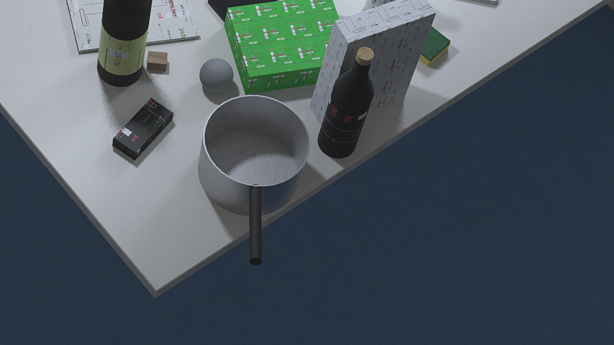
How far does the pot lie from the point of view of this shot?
About 3.26 m.
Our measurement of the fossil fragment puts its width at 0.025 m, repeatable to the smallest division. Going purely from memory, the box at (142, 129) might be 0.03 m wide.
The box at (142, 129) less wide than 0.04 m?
Nope.
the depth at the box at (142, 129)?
About 3.22 m.
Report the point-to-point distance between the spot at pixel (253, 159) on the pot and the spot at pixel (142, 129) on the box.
About 0.22 m.
